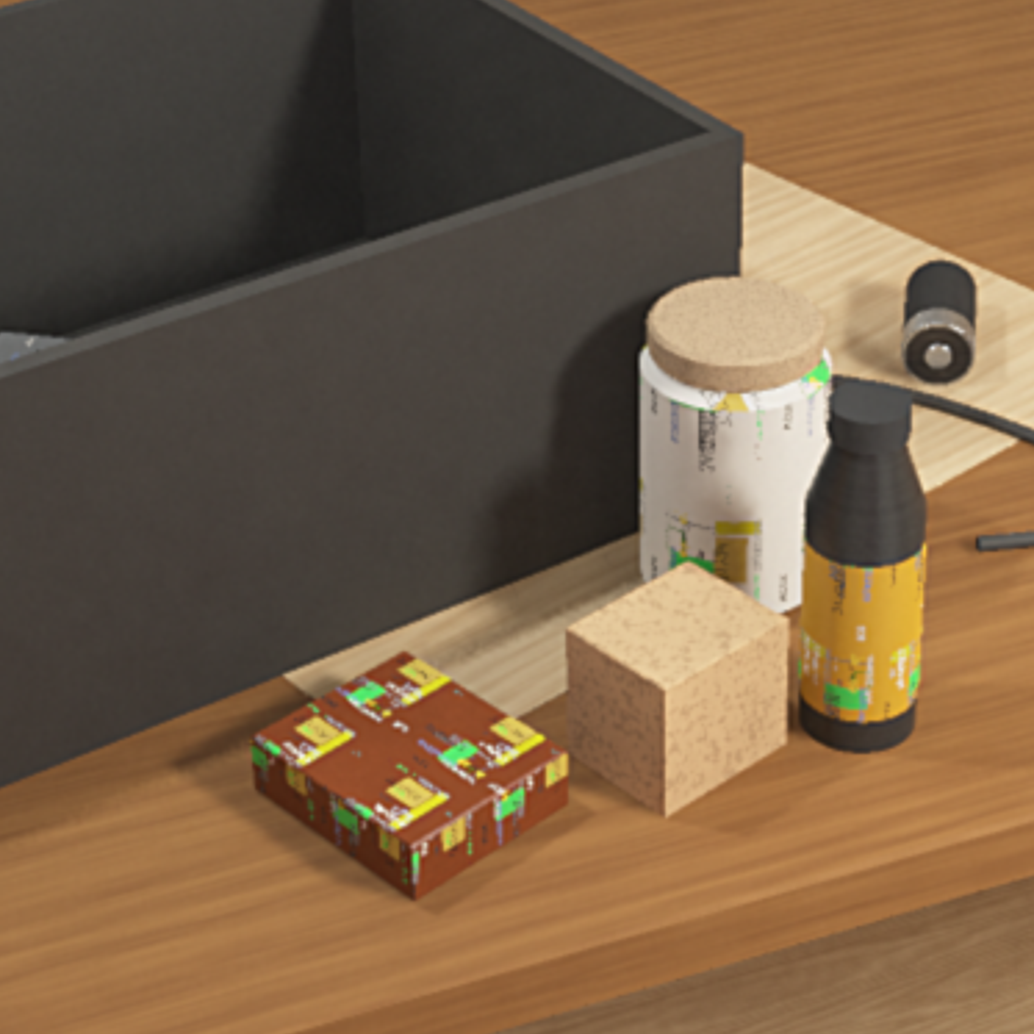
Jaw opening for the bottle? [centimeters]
4.2
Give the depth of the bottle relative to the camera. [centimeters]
103.5
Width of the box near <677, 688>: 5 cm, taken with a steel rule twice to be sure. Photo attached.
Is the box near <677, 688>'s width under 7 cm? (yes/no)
yes
